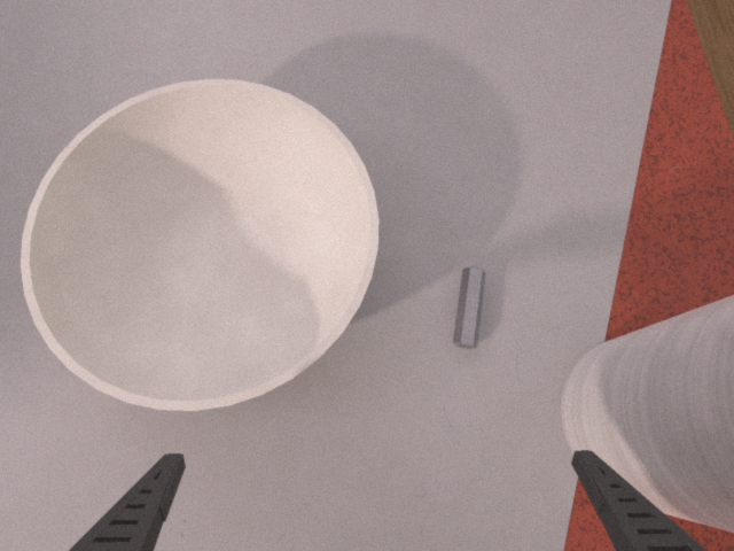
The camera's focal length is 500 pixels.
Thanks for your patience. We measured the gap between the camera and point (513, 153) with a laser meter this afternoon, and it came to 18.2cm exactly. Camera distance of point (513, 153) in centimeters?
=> 18.2cm
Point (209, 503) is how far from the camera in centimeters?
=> 14.7cm
